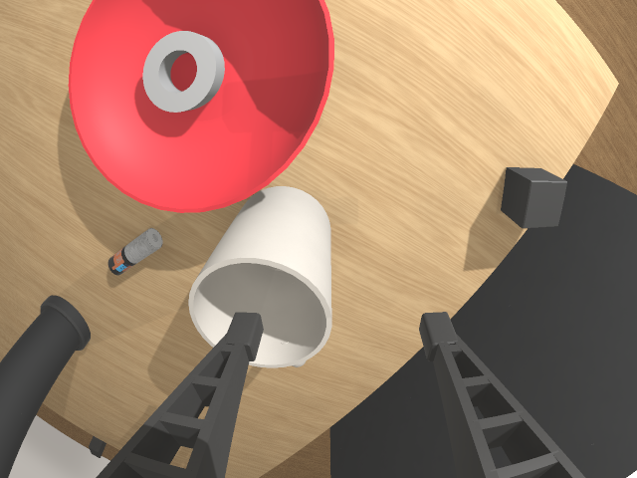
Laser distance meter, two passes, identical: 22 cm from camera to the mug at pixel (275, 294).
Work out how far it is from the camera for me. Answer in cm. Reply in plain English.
Depth: 22 cm.
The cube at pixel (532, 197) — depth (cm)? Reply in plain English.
Depth: 17.6 cm.
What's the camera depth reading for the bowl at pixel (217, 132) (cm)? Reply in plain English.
19.7 cm.
